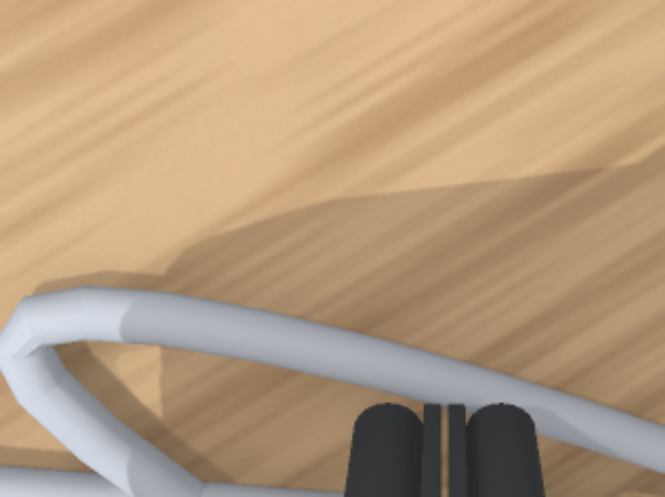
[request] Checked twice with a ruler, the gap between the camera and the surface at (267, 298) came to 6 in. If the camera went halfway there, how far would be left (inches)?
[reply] 3 in
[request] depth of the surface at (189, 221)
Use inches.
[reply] approx. 5.8 in
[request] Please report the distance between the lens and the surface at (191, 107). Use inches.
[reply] approx. 5.5 in
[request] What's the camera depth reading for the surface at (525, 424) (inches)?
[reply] approx. 5.8 in
